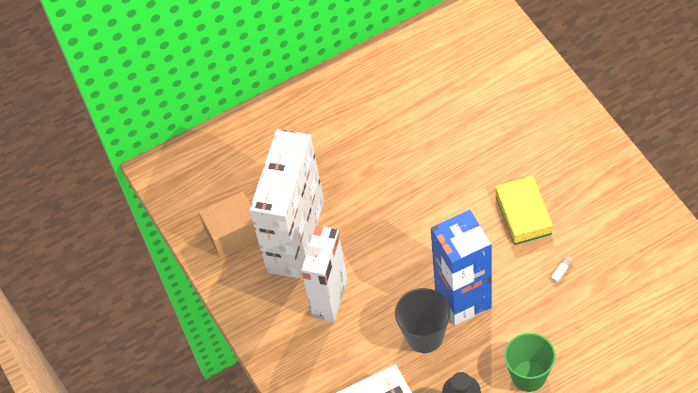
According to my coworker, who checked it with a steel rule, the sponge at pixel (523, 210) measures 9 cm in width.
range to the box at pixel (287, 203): 268 cm
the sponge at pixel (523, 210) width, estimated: 9 cm
